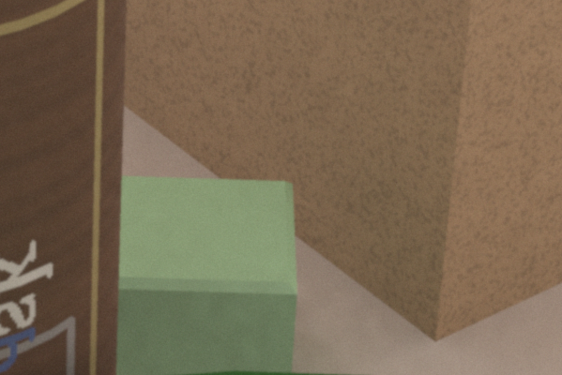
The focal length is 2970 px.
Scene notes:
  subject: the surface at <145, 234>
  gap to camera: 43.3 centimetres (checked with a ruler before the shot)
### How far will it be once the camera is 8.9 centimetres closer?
34.4 centimetres

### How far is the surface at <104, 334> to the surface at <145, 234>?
Roughly 7.1 centimetres

